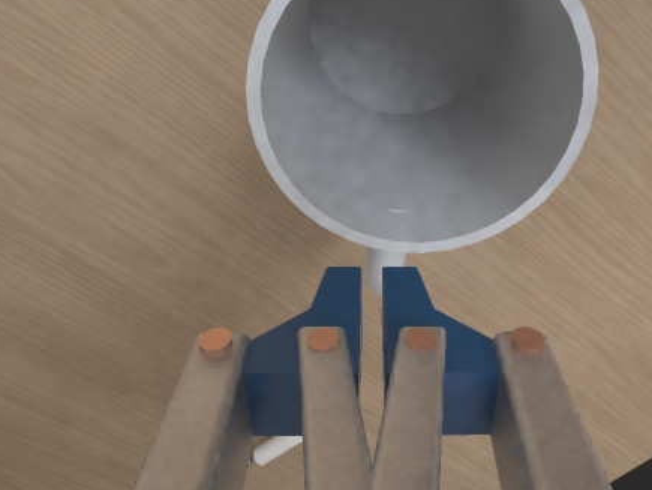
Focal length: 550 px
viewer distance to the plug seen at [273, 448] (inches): 12.3
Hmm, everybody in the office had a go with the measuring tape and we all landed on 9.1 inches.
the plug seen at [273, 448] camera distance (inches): 9.1
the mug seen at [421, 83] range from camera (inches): 5.8
